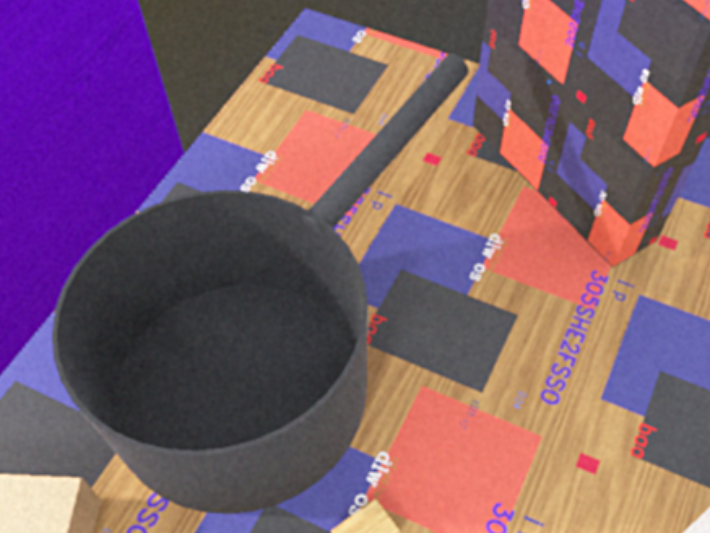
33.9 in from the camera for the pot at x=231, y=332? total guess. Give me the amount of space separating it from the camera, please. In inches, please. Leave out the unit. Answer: 25.1
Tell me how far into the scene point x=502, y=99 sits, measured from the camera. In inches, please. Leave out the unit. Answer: 27.5
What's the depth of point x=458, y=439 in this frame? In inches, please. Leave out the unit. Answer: 22.9
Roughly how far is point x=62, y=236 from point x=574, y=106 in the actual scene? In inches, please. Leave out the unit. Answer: 27.1
